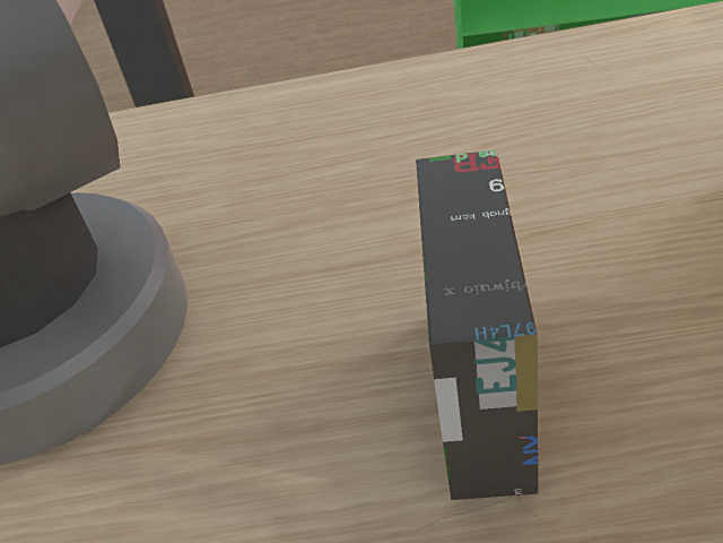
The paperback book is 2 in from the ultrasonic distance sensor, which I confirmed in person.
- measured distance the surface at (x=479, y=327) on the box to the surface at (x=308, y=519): 3.8 in
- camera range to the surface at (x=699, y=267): 12.3 in
